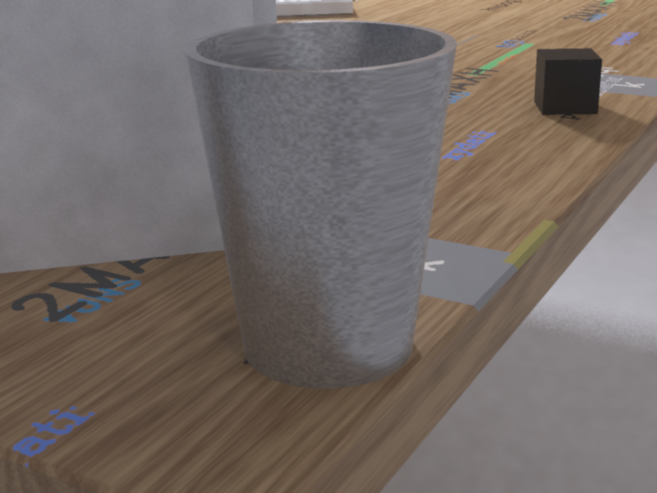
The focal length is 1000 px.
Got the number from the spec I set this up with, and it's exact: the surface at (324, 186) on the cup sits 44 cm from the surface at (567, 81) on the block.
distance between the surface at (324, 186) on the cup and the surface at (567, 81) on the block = 44 cm.
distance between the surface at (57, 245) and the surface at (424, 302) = 18 cm.
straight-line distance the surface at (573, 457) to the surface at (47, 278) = 194 cm.
